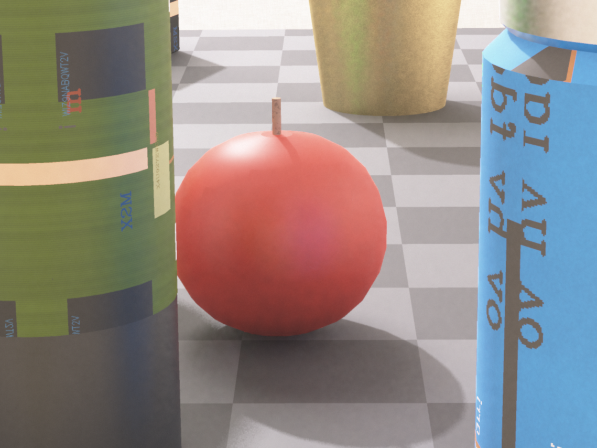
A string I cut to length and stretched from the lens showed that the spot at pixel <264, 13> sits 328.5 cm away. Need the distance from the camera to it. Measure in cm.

328.5 cm

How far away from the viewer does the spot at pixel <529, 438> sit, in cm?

34.5 cm

